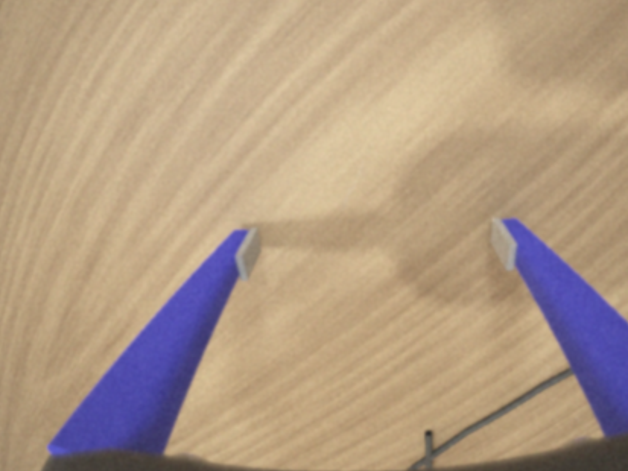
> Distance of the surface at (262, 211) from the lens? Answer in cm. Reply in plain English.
It's 11.5 centimetres away.
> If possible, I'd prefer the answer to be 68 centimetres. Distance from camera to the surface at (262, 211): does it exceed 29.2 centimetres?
Nope
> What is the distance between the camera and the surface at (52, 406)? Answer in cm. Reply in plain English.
Somewhere near 19 centimetres.
